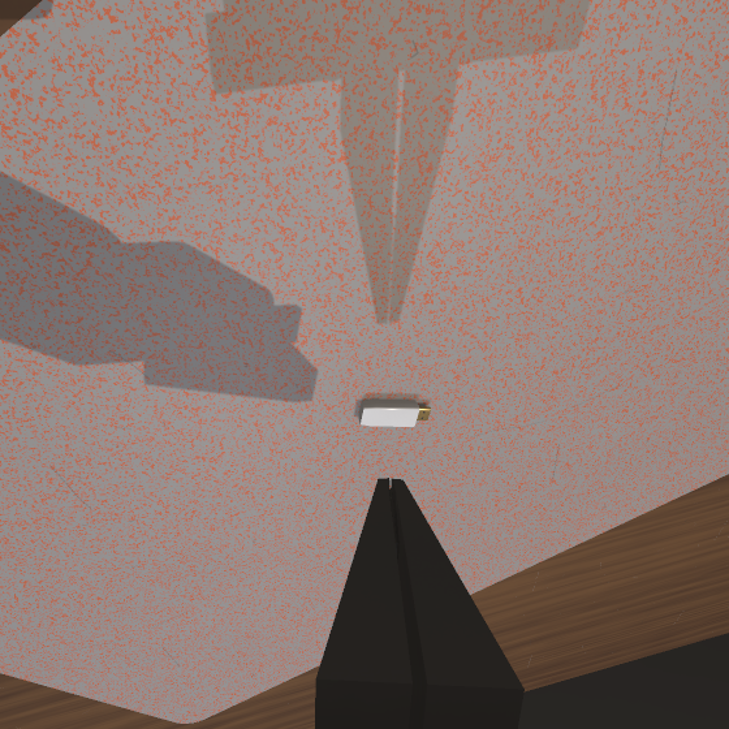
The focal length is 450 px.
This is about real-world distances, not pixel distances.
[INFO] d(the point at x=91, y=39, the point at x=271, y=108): 0.05 metres.
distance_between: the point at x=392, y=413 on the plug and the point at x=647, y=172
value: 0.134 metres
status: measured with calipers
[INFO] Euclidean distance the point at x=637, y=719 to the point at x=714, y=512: 0.305 metres.
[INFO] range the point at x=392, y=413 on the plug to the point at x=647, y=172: 0.134 metres.
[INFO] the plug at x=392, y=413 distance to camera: 0.201 metres.
